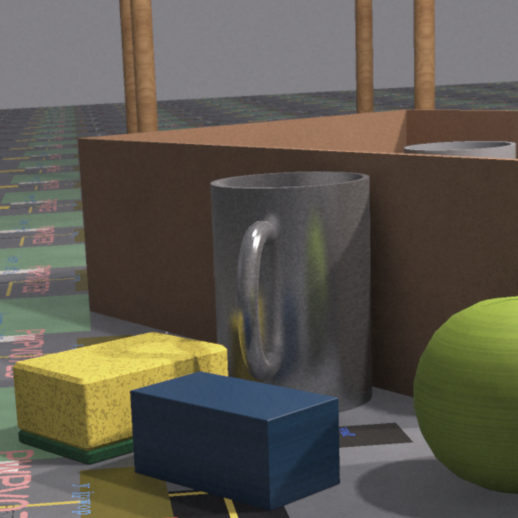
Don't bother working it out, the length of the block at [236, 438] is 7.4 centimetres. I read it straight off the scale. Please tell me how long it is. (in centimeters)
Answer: 7.4 centimetres
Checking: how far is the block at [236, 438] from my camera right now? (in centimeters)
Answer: 42.8 centimetres
